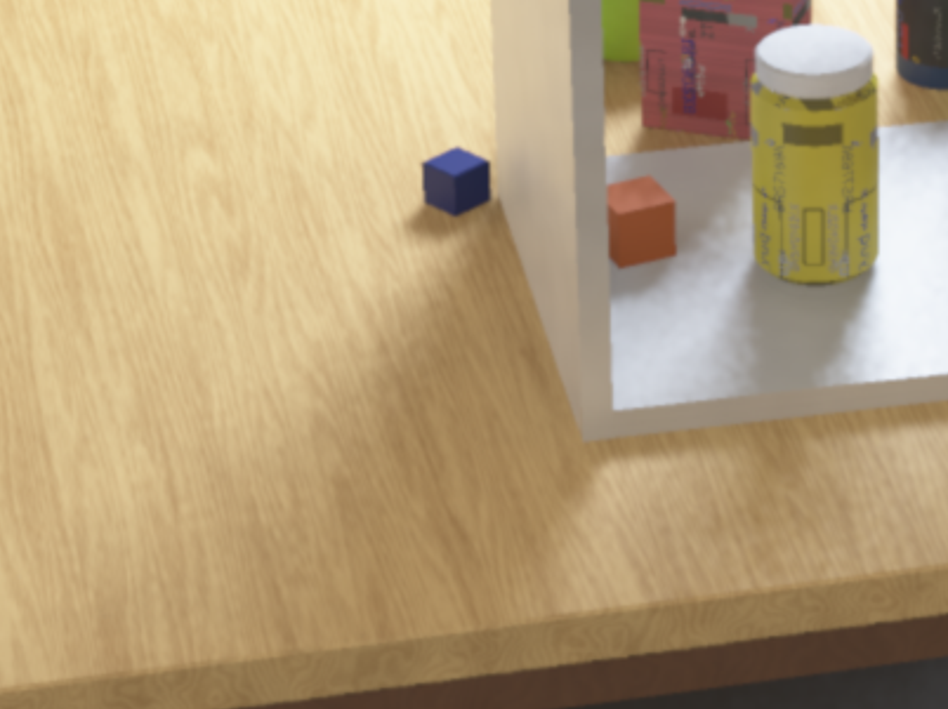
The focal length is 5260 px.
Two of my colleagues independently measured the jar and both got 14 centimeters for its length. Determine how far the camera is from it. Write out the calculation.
Physical size ≈ 14.0 cm (as stated)
Opposite edges: (814, 27), (814, 283)
Apparent size = 283 - 27 = 256 px
Distance = focal length * physical size / apparent size = 5260 * 14.0 / 256 = 287.7 cm
